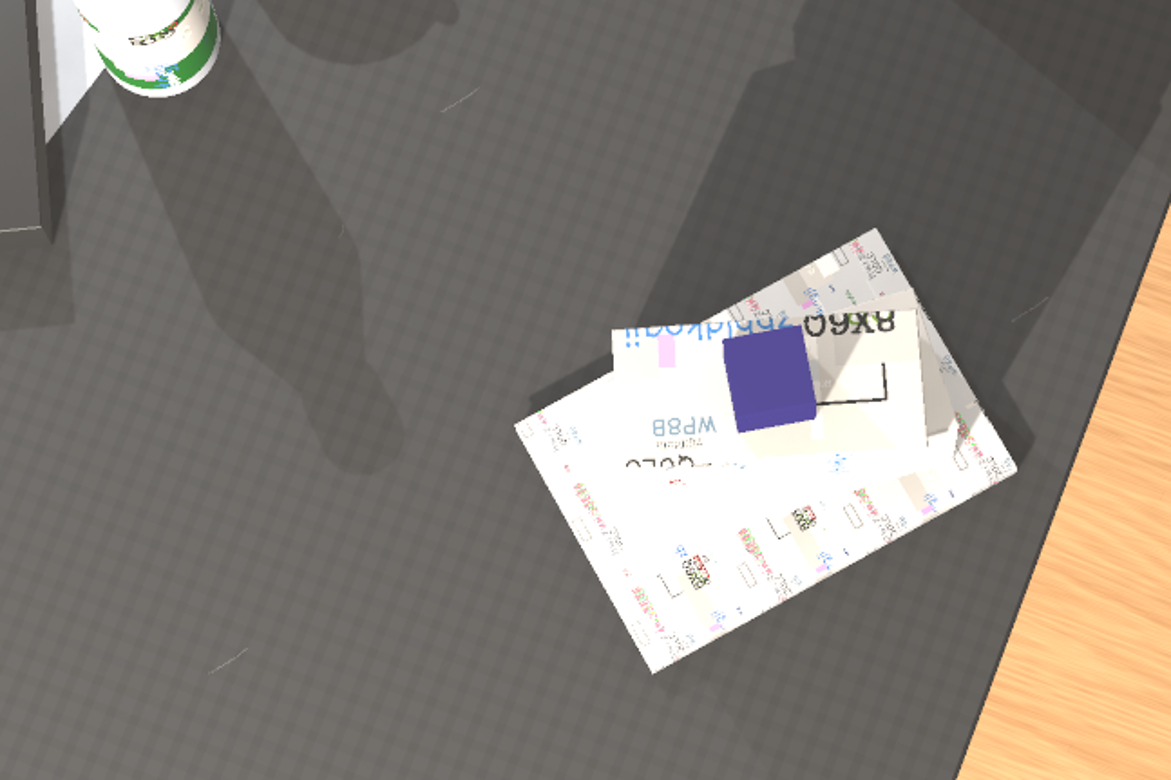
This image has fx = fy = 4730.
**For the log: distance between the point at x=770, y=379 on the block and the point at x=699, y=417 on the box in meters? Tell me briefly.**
Straight line: 0.05 meters.

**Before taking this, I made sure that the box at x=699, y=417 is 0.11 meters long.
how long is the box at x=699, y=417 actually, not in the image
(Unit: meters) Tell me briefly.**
Based on your figure, 0.11 meters.

